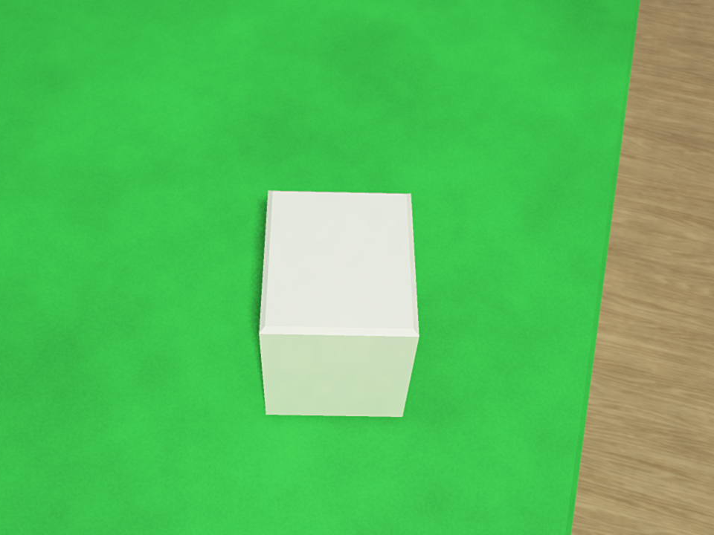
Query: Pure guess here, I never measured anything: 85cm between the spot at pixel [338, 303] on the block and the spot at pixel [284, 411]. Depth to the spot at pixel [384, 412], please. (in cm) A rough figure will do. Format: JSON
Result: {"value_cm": 26}
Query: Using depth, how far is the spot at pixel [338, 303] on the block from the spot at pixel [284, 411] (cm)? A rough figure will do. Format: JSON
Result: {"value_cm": 5}
